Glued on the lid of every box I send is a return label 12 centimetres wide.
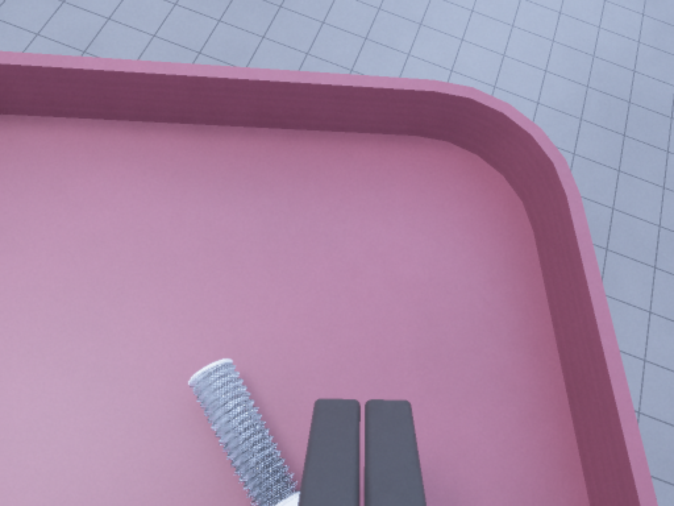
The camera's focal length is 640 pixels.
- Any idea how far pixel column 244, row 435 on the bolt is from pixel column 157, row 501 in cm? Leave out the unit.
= 2.7
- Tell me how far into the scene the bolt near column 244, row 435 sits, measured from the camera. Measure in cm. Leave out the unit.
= 14.5
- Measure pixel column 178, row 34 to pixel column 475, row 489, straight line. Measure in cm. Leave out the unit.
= 16.8
